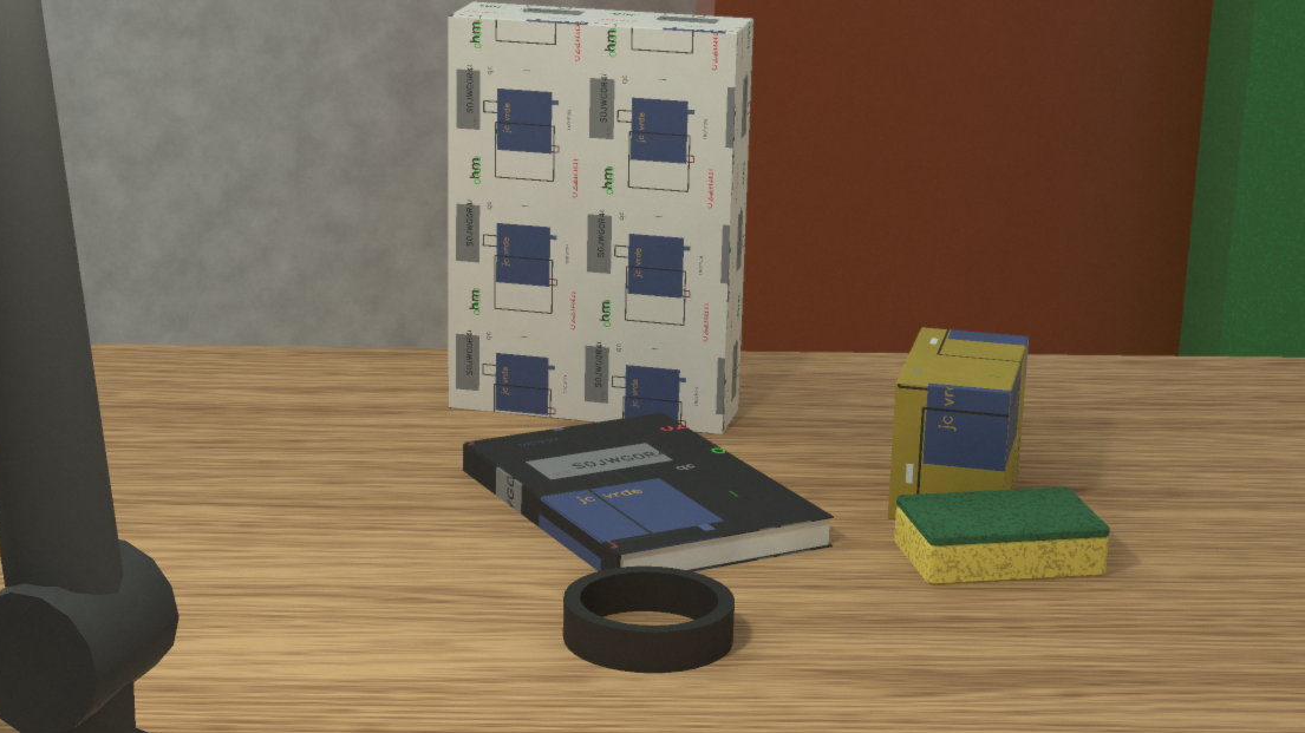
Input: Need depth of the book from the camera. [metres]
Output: 1.62 meters.
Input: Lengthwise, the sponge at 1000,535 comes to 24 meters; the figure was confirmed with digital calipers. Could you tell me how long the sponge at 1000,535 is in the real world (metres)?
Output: About 0.13 meters, going by the photo. Is 24 meters a typo?
